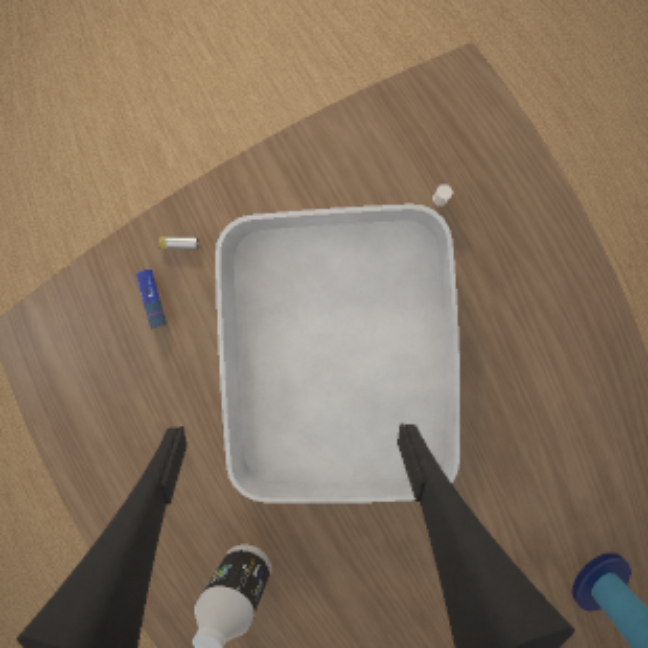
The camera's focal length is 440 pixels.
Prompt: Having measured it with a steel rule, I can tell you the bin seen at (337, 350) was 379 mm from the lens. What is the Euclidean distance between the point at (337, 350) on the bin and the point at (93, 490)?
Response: ~304 mm.

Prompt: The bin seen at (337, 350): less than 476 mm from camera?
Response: Yep.

